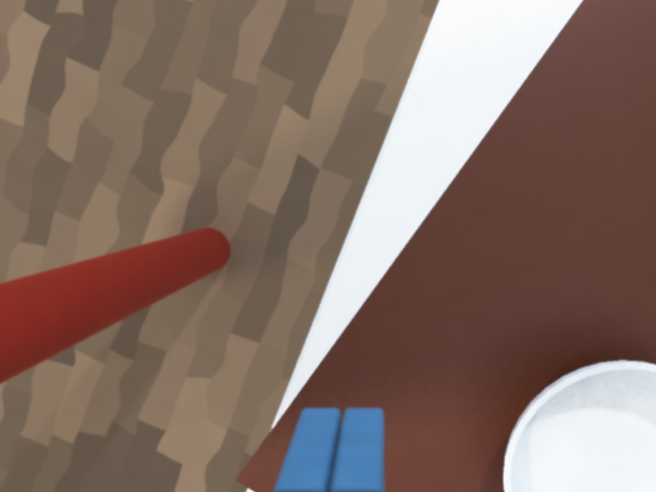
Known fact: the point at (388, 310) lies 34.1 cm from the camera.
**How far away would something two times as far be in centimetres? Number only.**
68.2

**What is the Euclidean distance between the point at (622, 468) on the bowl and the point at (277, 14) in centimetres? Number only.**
125

